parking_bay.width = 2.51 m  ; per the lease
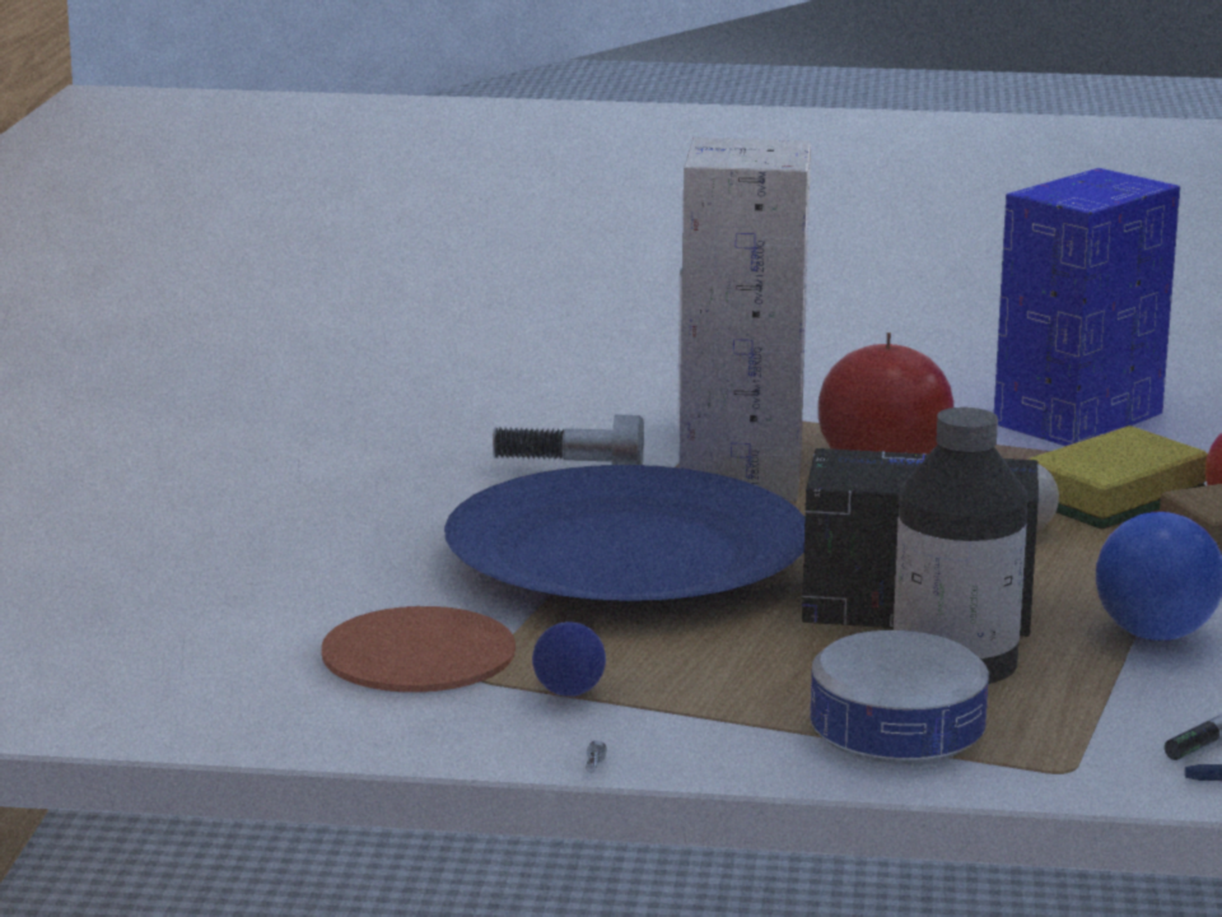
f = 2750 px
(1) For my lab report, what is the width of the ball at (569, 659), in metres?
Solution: 0.04
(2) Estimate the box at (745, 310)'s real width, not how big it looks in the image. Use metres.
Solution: 0.07
